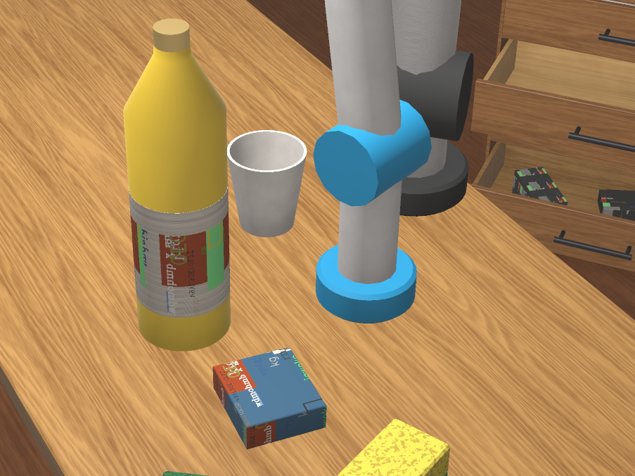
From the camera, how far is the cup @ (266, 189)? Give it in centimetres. 136.5 centimetres
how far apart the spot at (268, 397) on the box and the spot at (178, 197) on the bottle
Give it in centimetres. 18.9 centimetres
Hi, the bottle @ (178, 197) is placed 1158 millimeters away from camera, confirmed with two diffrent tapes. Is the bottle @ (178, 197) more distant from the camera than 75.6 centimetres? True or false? true
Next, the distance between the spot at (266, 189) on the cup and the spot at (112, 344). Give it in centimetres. 22.8 centimetres
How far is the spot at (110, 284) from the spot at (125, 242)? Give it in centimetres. 7.3 centimetres
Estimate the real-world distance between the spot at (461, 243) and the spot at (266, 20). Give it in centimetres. 55.8 centimetres
